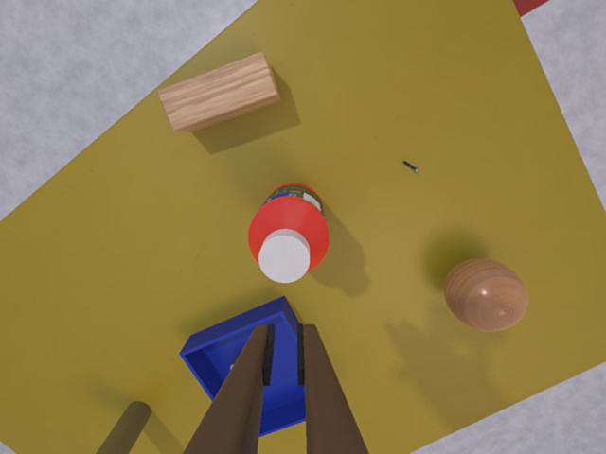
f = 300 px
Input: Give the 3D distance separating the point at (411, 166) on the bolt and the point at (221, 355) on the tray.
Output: 28.8 cm
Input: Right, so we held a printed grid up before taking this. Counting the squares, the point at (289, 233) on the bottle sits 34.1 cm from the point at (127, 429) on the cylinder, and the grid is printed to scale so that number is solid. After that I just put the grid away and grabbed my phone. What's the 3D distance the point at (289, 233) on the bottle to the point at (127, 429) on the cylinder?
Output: 34.1 cm
